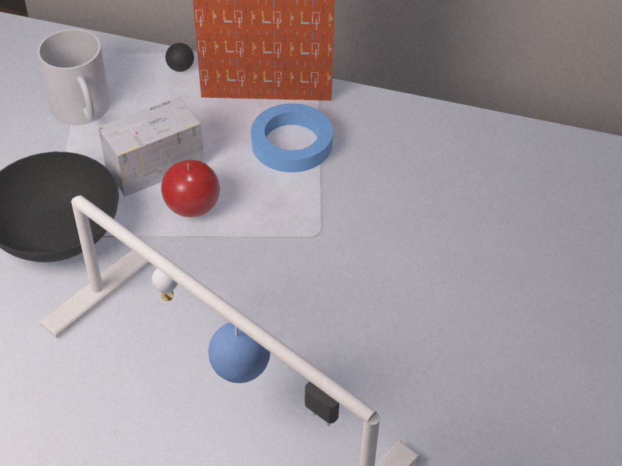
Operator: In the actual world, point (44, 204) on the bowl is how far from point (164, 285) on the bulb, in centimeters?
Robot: Around 34.5 centimetres
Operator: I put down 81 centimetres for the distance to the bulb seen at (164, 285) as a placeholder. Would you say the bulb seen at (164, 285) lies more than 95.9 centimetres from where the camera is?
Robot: Yes
